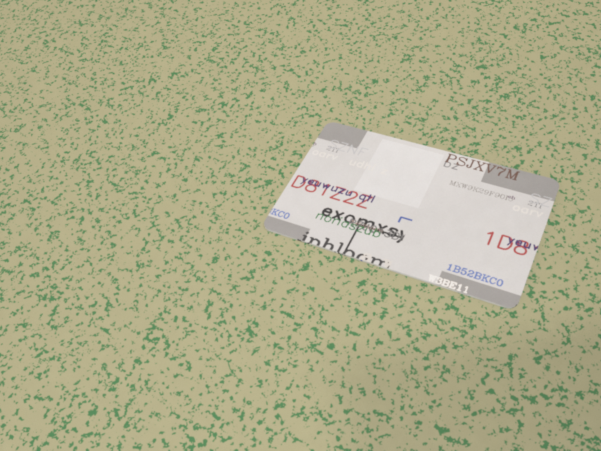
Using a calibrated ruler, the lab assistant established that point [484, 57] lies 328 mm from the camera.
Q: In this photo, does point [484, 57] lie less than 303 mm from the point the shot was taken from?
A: No
